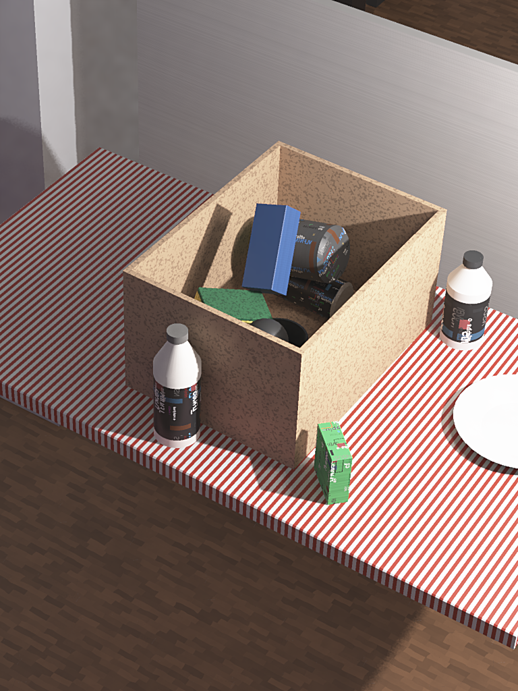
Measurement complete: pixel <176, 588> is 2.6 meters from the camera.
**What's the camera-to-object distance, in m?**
The depth is 2.6 meters.

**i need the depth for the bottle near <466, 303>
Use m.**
1.96 meters.

